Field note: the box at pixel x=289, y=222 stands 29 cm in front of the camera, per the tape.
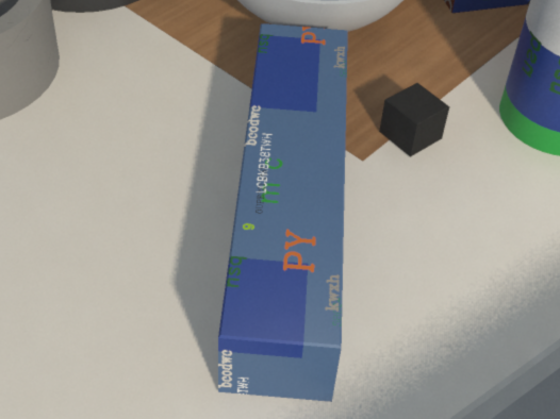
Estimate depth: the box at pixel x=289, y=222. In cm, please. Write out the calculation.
Distance from the camera ≈ 29.0 cm (given)
Answer: 29.0 cm
